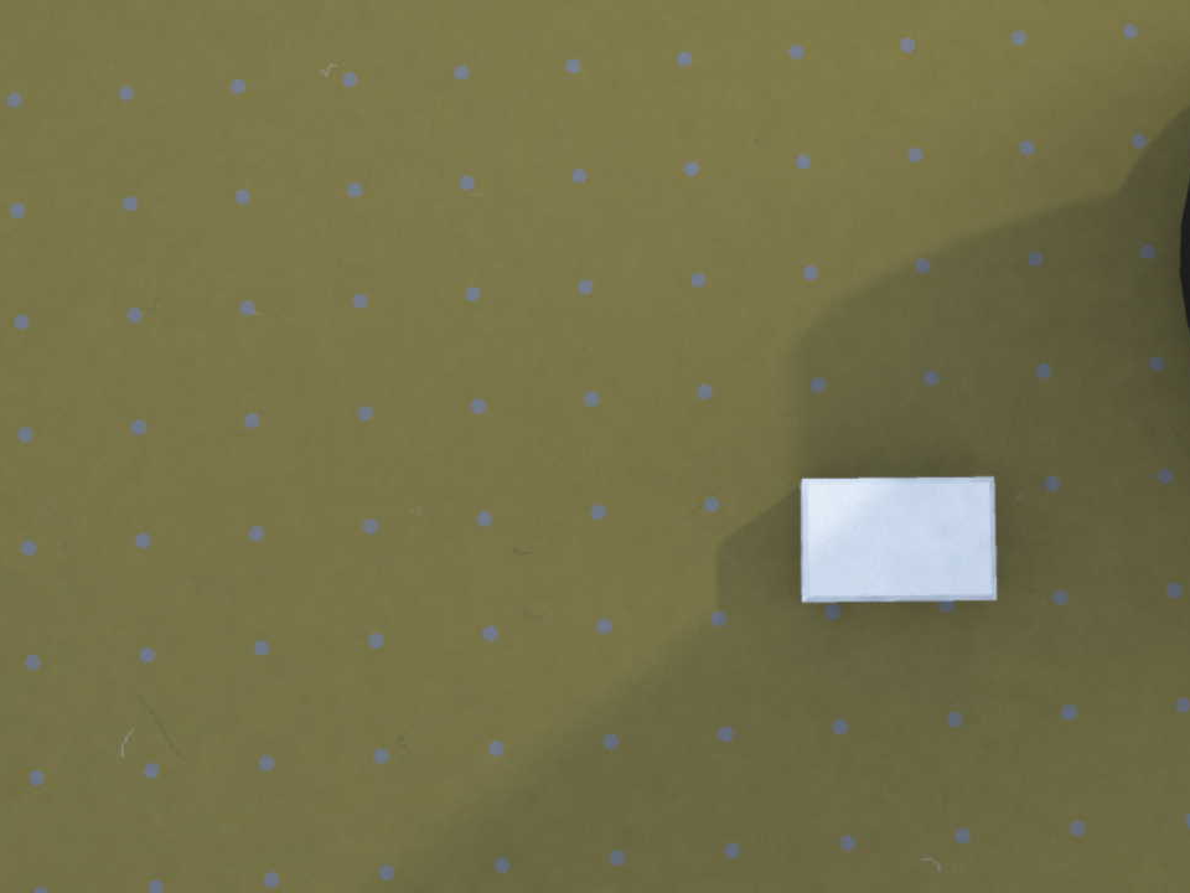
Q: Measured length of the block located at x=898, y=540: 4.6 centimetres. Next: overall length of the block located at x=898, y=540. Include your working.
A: True size: about 4.6 cm, as given
So the length is 4.6 cm.
